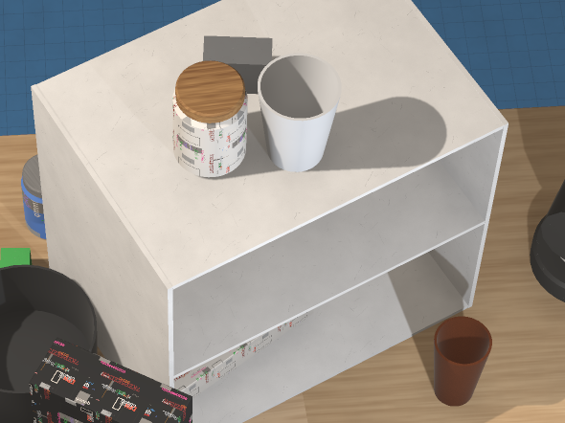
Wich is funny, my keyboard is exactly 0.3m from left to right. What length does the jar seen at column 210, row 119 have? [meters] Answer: 0.12m
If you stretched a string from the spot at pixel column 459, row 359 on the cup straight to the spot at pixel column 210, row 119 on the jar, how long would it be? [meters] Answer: 0.52m
